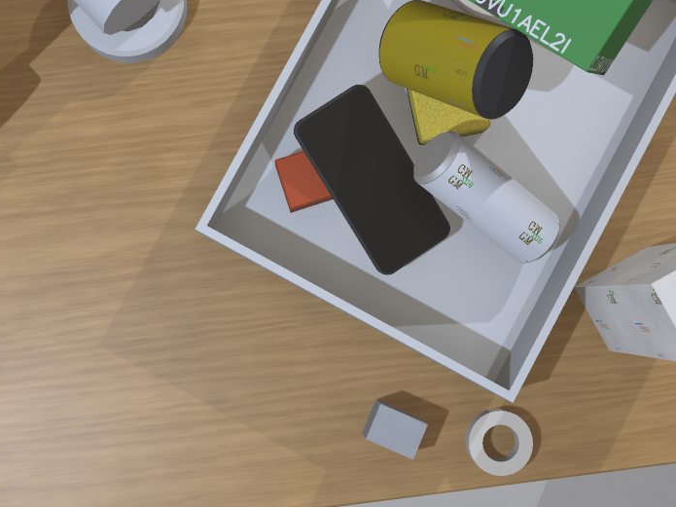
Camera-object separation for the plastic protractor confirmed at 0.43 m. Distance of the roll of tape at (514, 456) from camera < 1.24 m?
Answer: yes
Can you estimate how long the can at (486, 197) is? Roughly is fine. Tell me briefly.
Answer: Along its longest axis, the can at (486, 197) measures 0.14 m.
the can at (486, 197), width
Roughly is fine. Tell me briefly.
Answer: The can at (486, 197) measures 0.05 m across.
